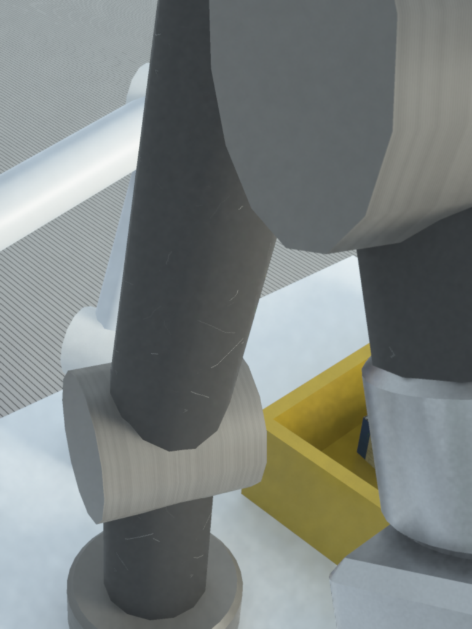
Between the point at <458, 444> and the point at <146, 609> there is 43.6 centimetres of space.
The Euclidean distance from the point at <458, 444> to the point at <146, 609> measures 43.6 centimetres.
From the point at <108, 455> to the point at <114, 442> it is 0.7 centimetres.
